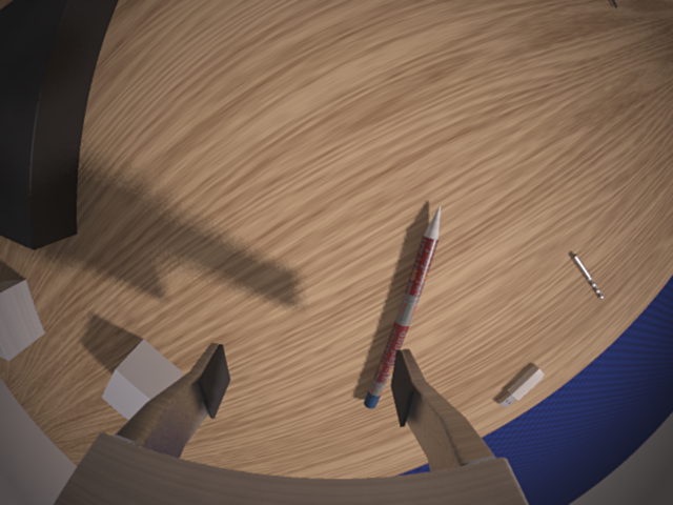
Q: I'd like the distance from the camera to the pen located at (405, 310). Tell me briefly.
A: The distance between the lens and the pen located at (405, 310) is 15.5 centimeters.
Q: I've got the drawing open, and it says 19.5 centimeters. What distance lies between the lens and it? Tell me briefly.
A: Relative to the camera, the pen located at (405, 310) sits at a depth of 19.5 centimeters.
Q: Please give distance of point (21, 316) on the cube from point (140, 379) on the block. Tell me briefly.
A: The distance from point (21, 316) on the cube to point (140, 379) on the block is 20.2 centimeters.
